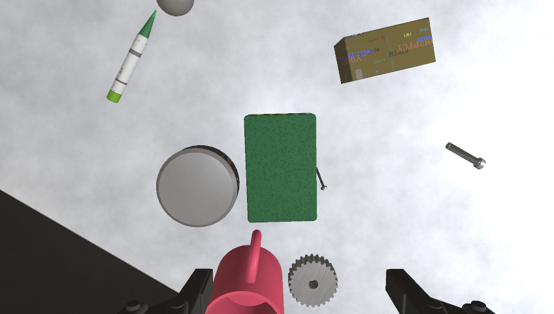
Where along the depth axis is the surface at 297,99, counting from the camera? Roughly 40.2 cm from the viewpoint.
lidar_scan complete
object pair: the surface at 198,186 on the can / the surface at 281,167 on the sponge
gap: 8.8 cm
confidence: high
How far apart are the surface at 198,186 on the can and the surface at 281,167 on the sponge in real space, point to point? Straight line: 8.8 cm.
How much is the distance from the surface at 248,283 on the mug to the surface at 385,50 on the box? It comes to 24.8 cm.
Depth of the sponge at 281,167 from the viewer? The depth is 37.8 cm.
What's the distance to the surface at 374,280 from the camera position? The camera is 43.4 cm from the surface at 374,280.
